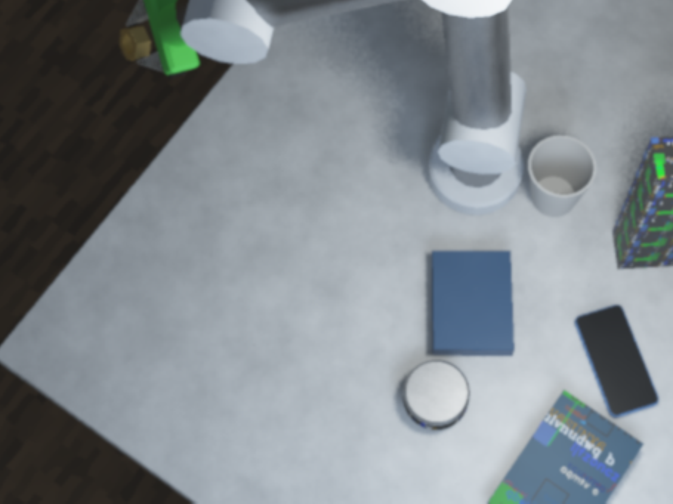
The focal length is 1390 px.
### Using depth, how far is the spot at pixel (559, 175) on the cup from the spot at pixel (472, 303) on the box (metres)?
0.23 meters

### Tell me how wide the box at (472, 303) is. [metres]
0.1 meters

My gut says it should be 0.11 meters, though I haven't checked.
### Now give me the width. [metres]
0.1 meters

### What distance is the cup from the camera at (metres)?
1.91 meters

